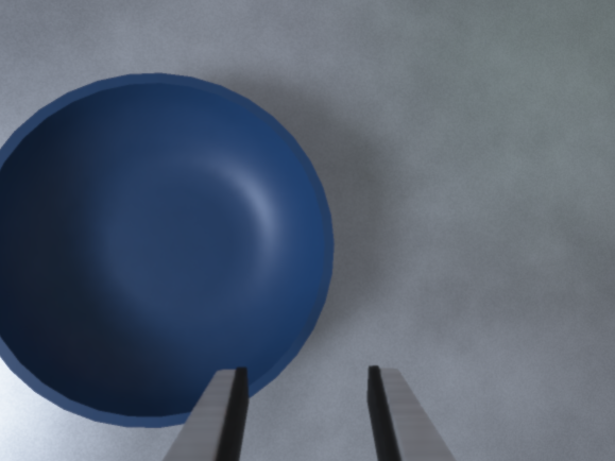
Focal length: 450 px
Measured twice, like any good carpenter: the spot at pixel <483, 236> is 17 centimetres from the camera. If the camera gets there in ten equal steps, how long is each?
1.7 centimetres.
